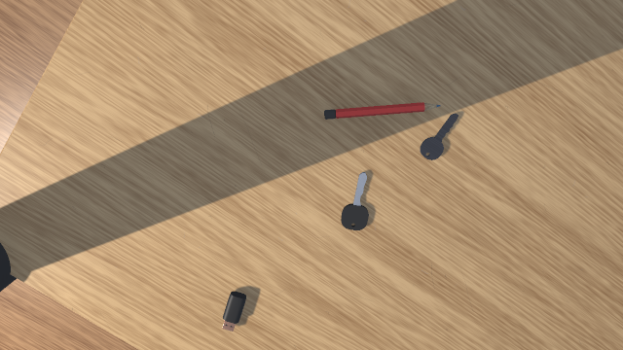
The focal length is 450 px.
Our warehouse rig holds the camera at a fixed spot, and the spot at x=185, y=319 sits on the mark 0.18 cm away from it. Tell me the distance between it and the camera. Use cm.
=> I think there's been a mix-up: it looks like 47.5 cm, not 0.18 cm.
